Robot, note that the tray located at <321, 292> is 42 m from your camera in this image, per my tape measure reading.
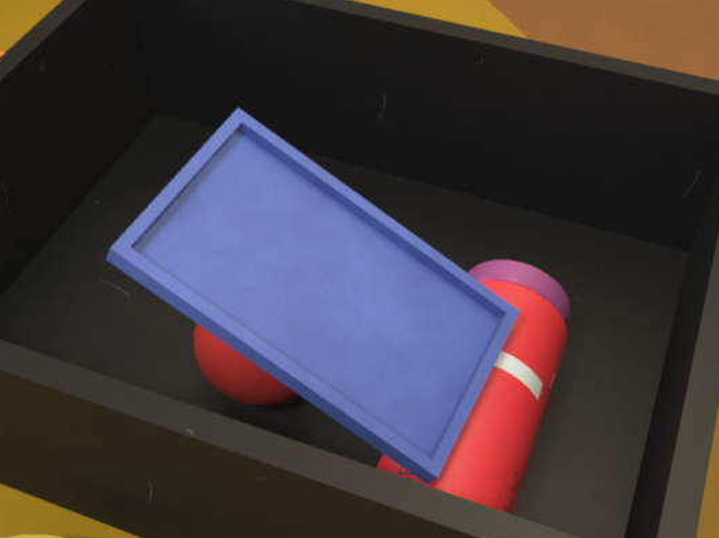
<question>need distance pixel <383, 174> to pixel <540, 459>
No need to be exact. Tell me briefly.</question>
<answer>They're about 23 centimetres apart.</answer>
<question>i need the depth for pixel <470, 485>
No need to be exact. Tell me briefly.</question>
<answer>I'd estimate 40 centimetres.</answer>
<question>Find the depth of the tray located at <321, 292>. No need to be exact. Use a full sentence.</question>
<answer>About 42 centimetres, going by the photo. Is 42 m a typo?</answer>
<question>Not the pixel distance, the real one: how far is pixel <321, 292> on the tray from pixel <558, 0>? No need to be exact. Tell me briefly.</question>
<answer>Somewhere around 192 centimetres.</answer>
